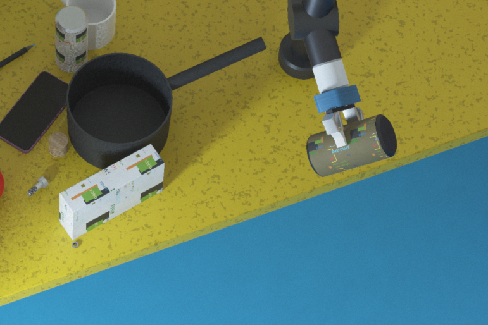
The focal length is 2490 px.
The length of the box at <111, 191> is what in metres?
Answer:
I'd say 0.19 metres.
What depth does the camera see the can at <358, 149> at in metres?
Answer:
Roughly 3.69 metres.
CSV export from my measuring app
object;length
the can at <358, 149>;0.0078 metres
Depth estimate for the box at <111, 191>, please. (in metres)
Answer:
The box at <111, 191> sits about 3.9 metres away.
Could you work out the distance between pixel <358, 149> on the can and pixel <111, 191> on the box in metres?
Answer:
Roughly 0.42 metres in a straight line.
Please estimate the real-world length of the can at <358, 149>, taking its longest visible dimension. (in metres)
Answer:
That 0.0078 metres doesn't fit this picture. I'd estimate 0.13 metres.
